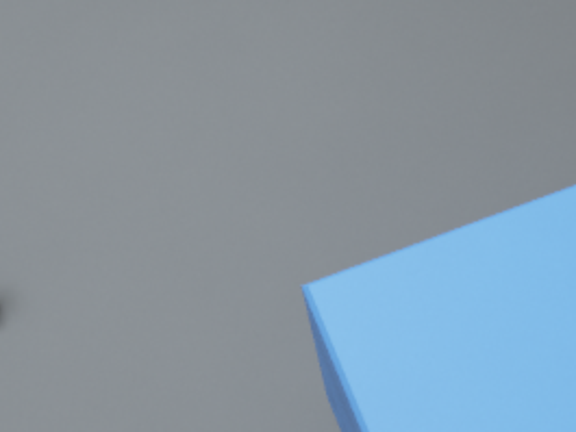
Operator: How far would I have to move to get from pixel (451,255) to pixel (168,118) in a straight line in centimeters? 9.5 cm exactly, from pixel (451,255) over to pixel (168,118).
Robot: 9.5 cm
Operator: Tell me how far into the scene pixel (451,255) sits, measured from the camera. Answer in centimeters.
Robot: 20.6 cm
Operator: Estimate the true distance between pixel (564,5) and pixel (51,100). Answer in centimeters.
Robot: 11.2 cm
